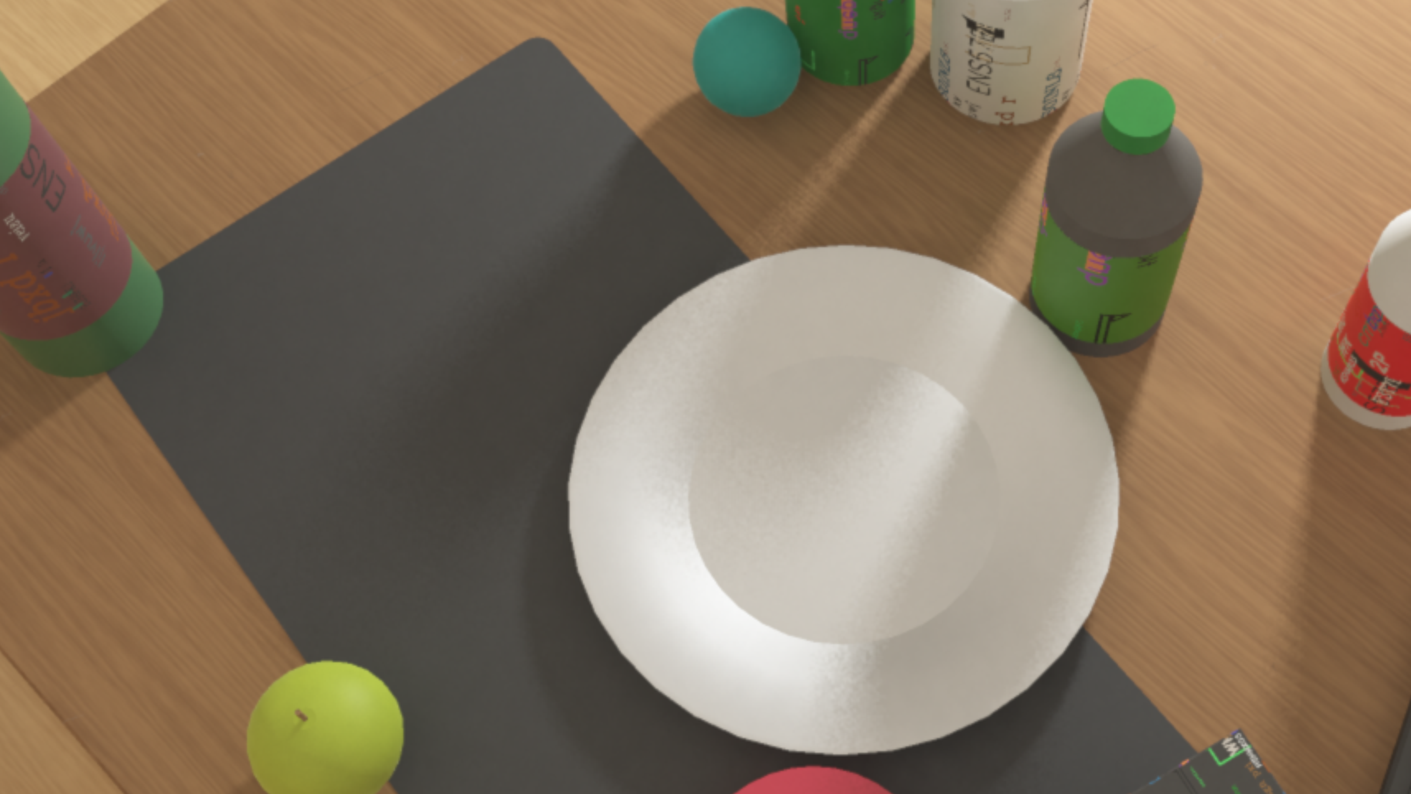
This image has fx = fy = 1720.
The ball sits 87.3 centimetres from the camera.
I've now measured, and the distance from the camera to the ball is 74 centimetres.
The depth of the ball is 74 centimetres.
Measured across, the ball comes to 4.6 centimetres.
